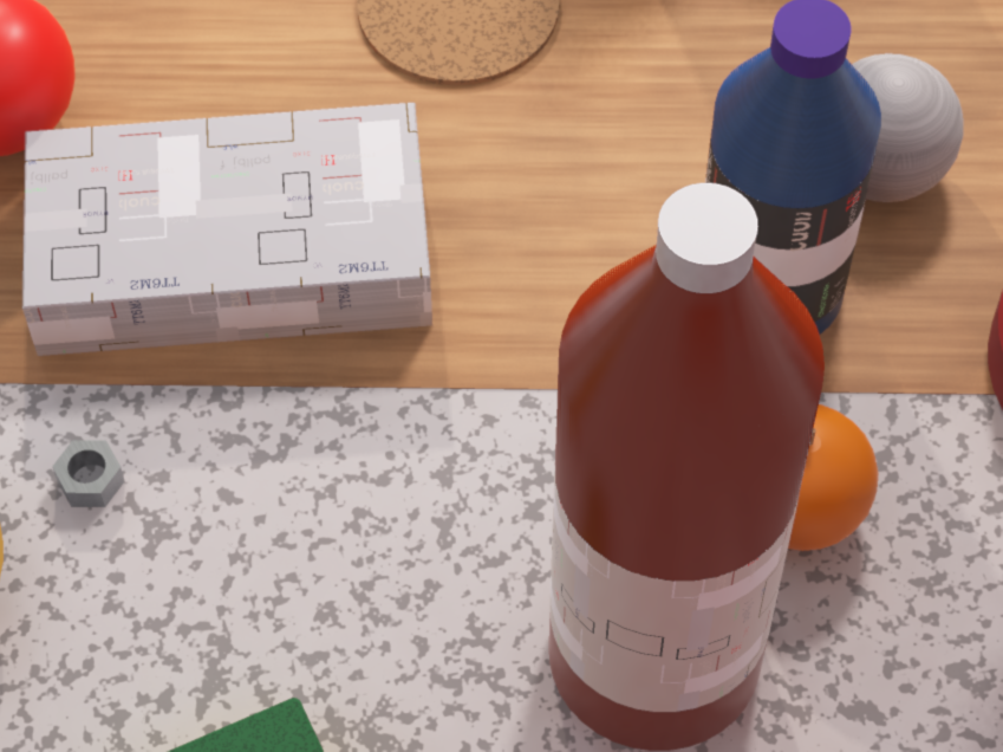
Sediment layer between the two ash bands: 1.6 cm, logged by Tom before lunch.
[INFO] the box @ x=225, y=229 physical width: 10.3 cm.
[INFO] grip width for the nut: 2.6 cm.
